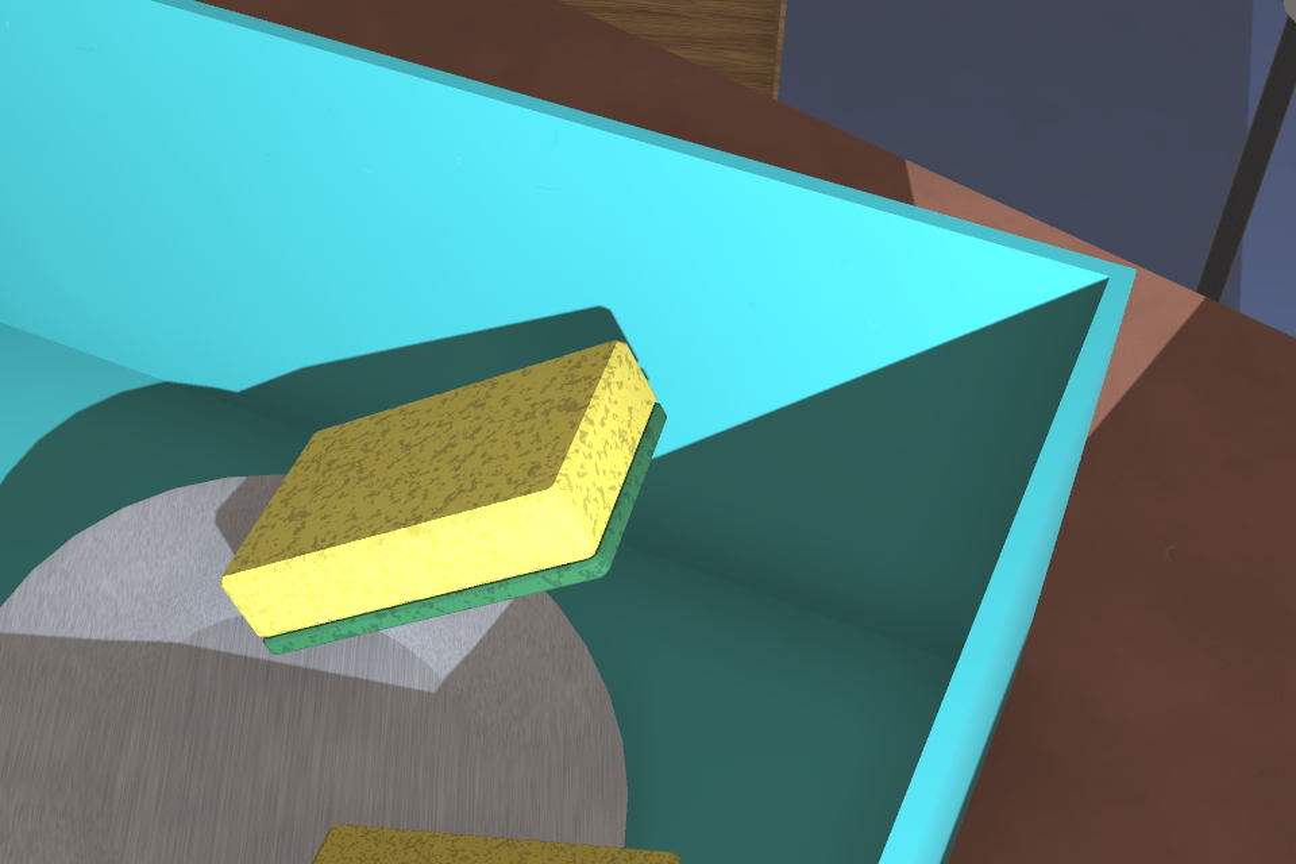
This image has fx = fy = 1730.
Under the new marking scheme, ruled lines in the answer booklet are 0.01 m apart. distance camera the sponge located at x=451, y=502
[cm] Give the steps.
Actual span ≈ 12.3 cm
Opposite edges: (222, 577), (657, 443)
Apparent span = √((657 - 222)² + (577 - 443)²) = 455 px
Depth = focal length × actual span / apparent span = 1730 × 12.3 / 455 = 46.8 cm
